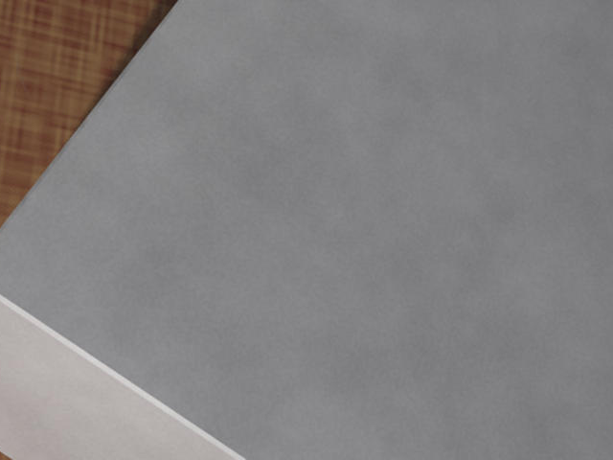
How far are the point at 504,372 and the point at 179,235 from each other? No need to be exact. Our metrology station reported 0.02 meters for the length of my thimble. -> Around 0.08 meters.
